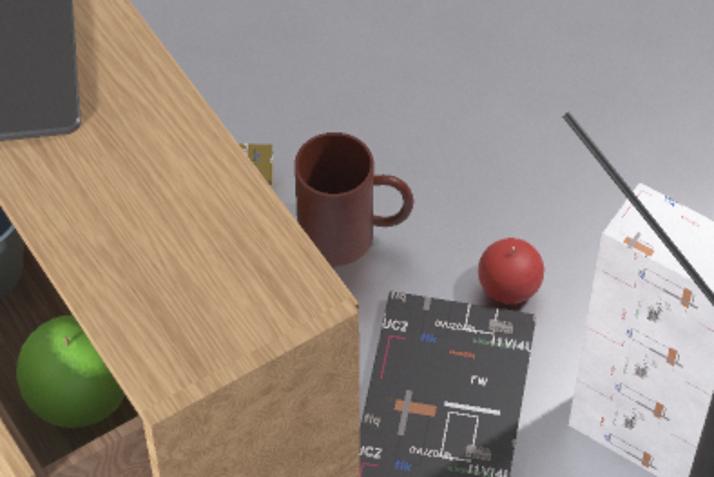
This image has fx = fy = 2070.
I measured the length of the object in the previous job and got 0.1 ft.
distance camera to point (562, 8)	6.8 ft
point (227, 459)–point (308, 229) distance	1.7 ft
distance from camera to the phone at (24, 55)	4.7 ft
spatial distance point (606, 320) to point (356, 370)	1.1 ft
